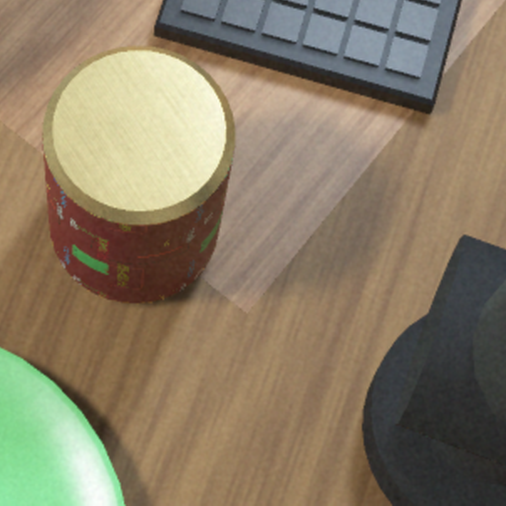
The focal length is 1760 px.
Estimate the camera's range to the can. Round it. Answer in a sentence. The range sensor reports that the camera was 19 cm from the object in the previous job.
The can sits 66 cm from the camera.
